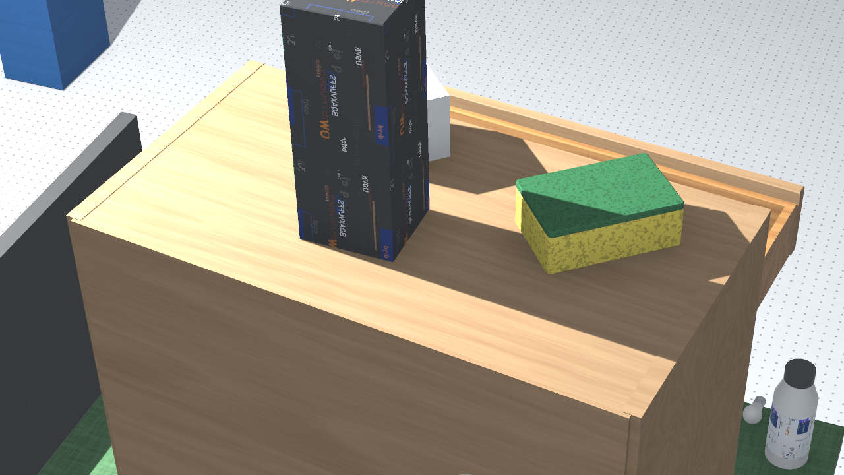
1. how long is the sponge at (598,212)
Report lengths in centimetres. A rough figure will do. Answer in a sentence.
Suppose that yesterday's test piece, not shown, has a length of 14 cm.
The true length of the sponge at (598,212), not its pixel size, is 12 cm.
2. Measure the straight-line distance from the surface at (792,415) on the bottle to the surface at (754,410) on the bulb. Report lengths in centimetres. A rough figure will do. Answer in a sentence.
A string stretched from the surface at (792,415) on the bottle to the surface at (754,410) on the bulb would measure 9 cm.
